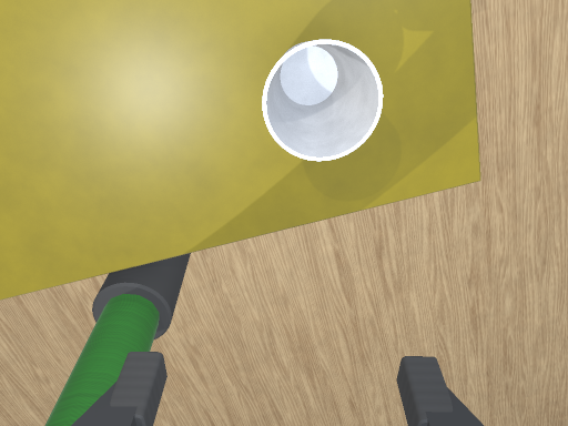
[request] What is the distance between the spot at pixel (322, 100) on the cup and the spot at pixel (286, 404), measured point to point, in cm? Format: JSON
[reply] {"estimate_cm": 183.9}
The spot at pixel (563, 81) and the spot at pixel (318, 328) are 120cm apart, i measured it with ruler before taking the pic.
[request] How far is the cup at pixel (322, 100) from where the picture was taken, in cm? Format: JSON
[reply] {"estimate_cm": 40.3}
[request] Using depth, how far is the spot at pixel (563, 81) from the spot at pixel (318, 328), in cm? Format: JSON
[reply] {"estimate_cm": 120}
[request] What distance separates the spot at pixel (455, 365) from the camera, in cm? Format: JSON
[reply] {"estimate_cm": 186.6}
